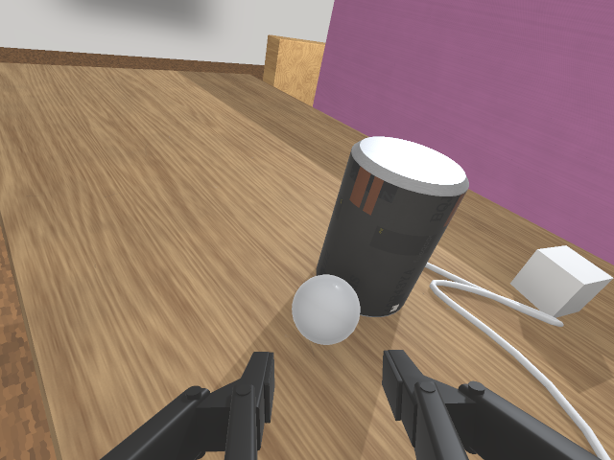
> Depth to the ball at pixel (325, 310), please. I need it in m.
0.183
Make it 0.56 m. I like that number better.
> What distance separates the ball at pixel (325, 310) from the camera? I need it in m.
0.183
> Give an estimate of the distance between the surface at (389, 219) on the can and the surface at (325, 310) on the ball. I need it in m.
0.063
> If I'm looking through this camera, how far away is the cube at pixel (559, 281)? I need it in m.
0.264
